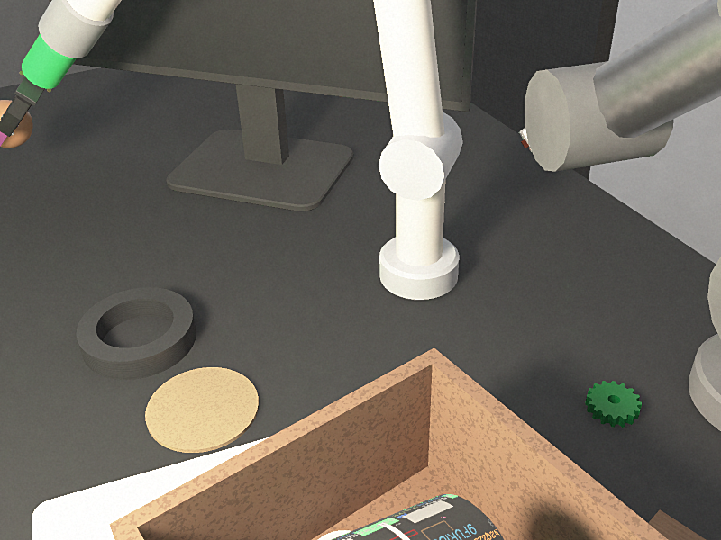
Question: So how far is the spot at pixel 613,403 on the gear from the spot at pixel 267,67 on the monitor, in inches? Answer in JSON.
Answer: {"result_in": 22.6}

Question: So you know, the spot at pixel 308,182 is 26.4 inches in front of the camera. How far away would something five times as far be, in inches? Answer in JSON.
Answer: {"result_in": 132}

